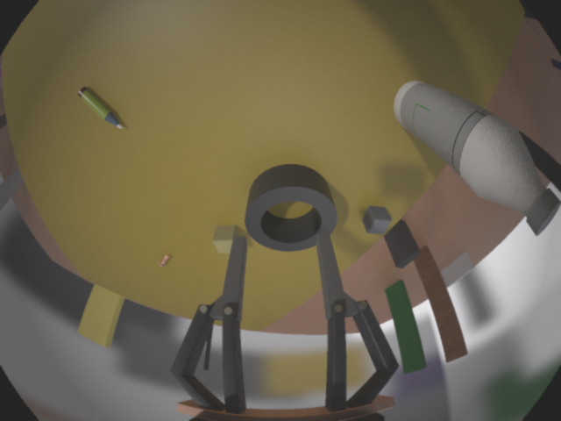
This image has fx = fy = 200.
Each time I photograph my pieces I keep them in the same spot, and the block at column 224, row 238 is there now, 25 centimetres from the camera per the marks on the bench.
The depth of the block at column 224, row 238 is 25 centimetres.
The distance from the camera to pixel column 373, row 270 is 176.5 centimetres.
